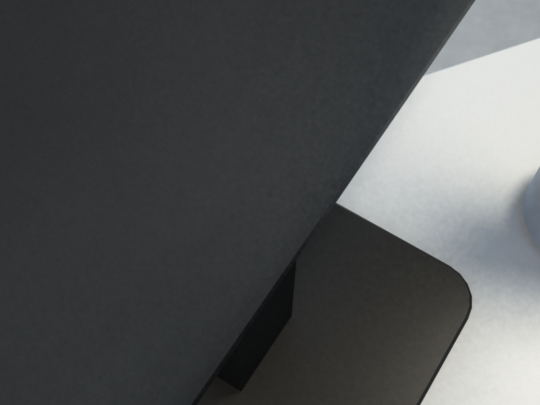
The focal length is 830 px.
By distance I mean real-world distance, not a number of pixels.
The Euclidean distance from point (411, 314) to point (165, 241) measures 0.311 meters.
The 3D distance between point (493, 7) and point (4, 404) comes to 1.674 meters.
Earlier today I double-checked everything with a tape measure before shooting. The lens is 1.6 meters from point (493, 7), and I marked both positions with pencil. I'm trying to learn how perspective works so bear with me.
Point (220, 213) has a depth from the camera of 0.227 meters.
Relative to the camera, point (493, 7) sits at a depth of 1.6 meters.
